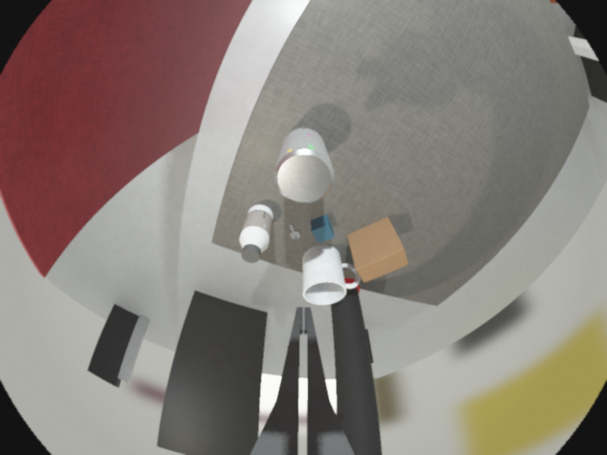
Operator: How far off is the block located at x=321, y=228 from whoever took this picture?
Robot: In camera coordinates, the block located at x=321, y=228 has a depth of 0.38 m.
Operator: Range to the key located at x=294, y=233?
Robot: The camera sees the key located at x=294, y=233 at a depth of 0.43 m.
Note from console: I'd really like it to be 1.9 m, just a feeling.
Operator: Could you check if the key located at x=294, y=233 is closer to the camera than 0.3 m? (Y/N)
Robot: N
